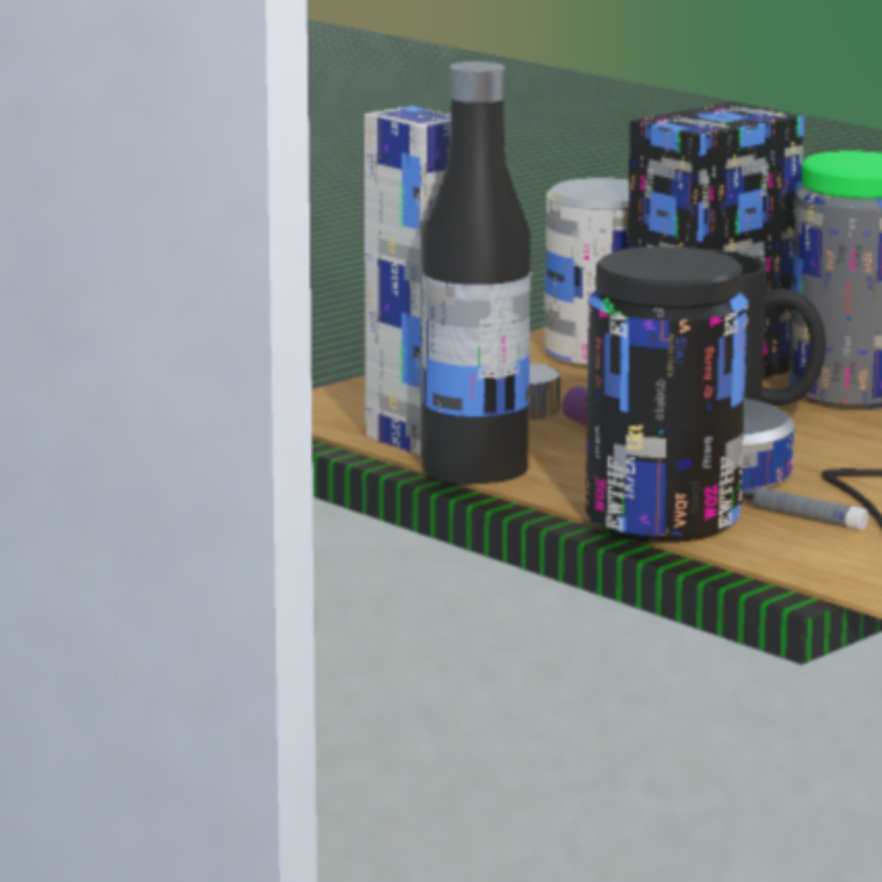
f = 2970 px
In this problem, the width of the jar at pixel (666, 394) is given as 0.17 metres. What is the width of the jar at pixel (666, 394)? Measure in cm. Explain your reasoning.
Actual span = 17.0 cm (as stated)
So the width is 17.0 cm.
